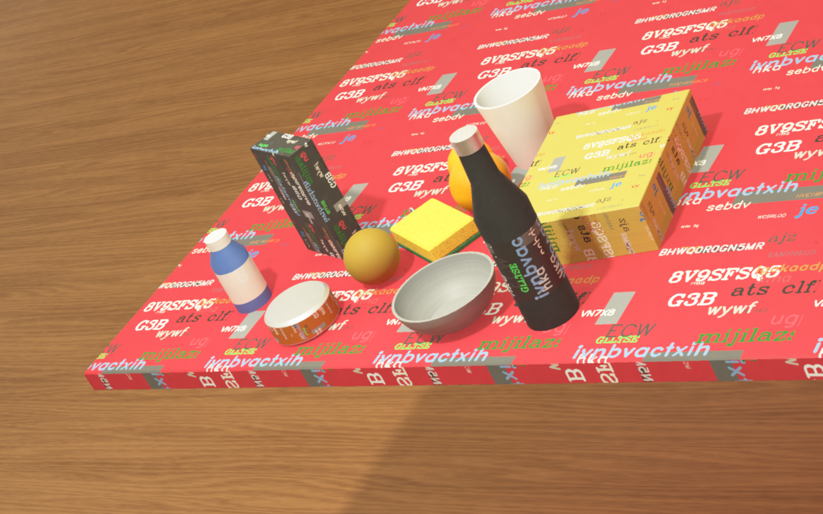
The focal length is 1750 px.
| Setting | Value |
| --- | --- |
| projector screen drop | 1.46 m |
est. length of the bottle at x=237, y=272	0.11 m
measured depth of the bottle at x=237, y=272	2.12 m
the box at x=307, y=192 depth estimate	2.1 m
